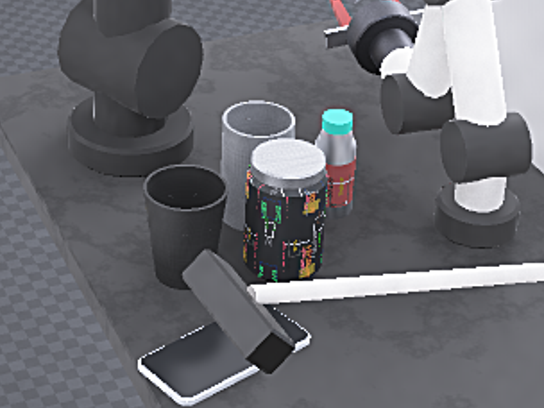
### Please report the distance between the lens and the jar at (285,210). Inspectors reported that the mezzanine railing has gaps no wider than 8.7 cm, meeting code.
148.3 cm

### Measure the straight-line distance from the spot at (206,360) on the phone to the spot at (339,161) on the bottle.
28.4 cm

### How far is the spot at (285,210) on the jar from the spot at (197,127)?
32.2 cm

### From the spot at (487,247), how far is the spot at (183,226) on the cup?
33 cm

